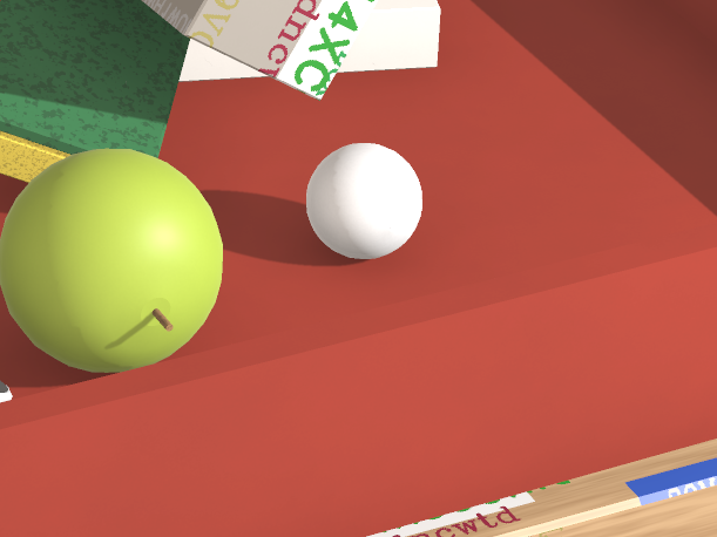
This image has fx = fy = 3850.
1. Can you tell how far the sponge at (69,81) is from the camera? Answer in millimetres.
1332 mm
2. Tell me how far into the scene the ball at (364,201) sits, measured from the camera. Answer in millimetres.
1296 mm
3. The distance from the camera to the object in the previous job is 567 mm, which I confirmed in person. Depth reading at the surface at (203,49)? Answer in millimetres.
1415 mm
